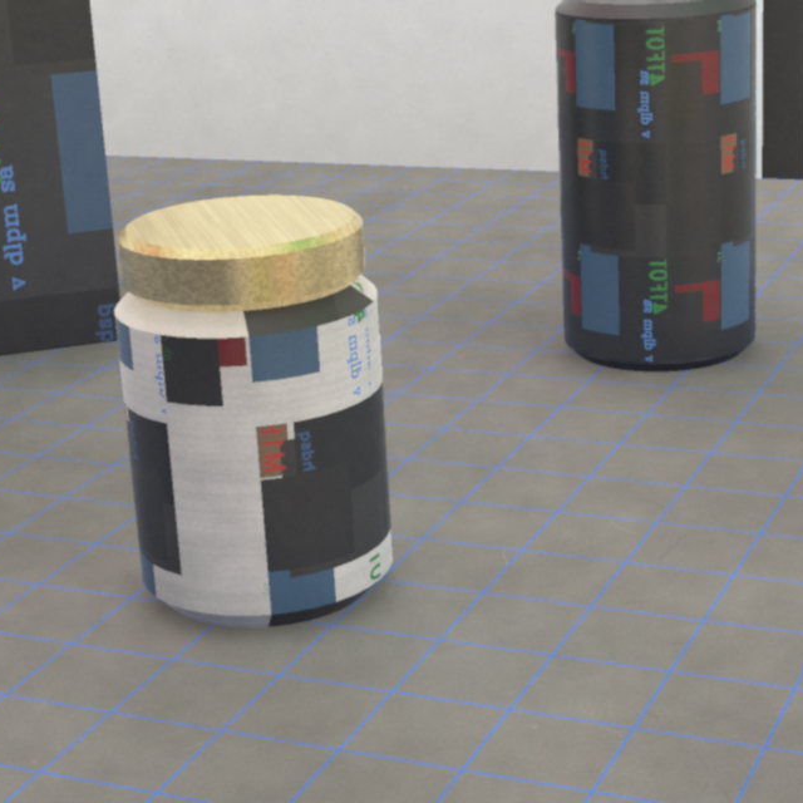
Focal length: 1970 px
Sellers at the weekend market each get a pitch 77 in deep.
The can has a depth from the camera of 25 in.
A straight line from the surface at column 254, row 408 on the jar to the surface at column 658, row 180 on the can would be 8.8 in long.
